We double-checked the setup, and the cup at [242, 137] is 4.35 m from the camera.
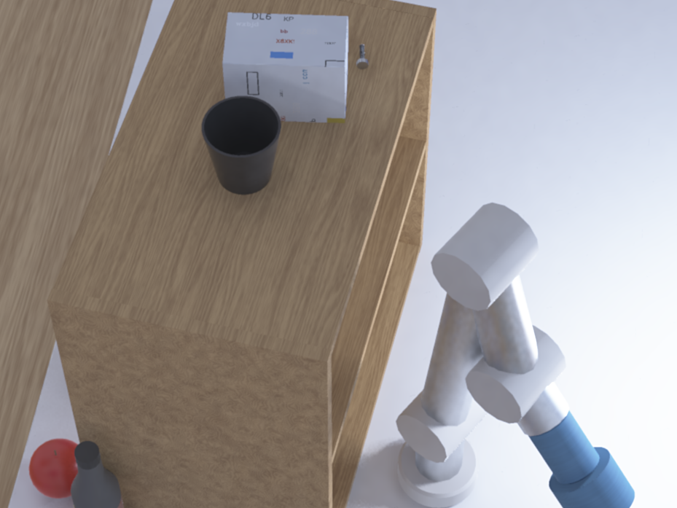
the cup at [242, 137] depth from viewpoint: 4.35 m.
